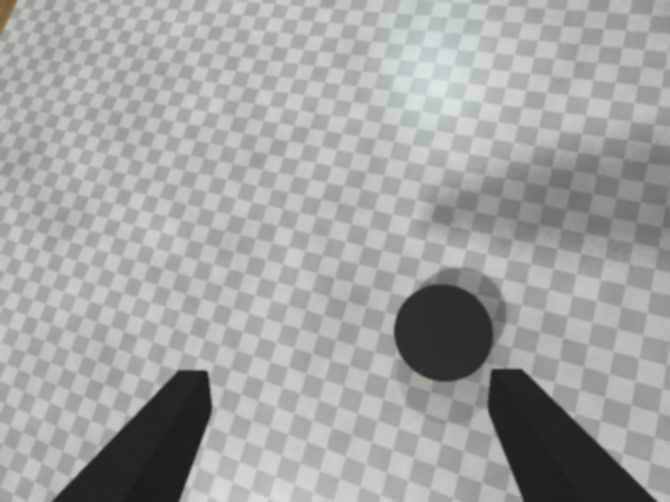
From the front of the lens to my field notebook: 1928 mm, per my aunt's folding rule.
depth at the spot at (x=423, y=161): 282 mm
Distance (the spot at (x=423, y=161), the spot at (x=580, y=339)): 134 mm
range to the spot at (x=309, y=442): 257 mm
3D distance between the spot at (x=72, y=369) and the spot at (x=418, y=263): 241 mm
